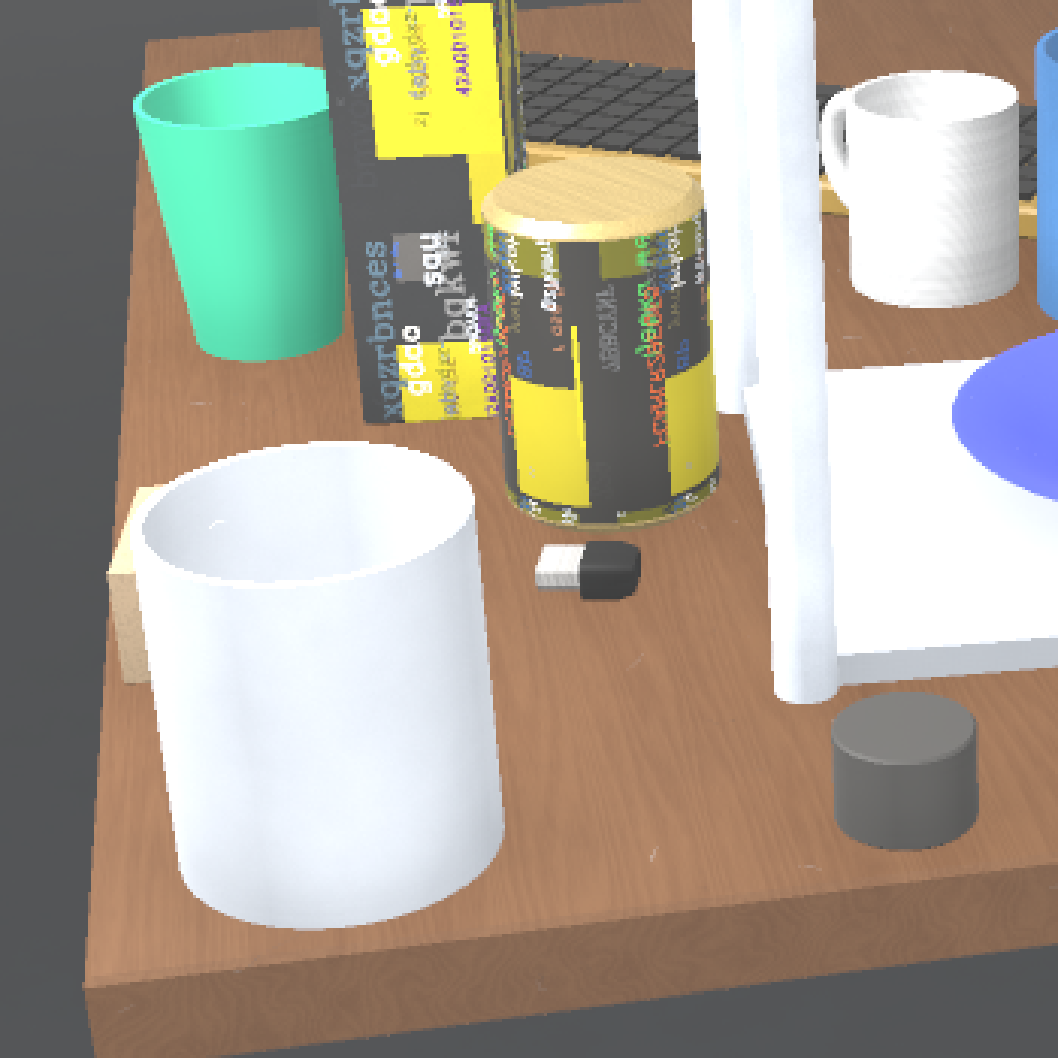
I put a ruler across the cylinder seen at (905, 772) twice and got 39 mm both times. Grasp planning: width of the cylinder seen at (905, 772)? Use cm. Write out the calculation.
True size = 3.9 cm (your figure)
There's nothing to calculate: the width is 3.9 cm.
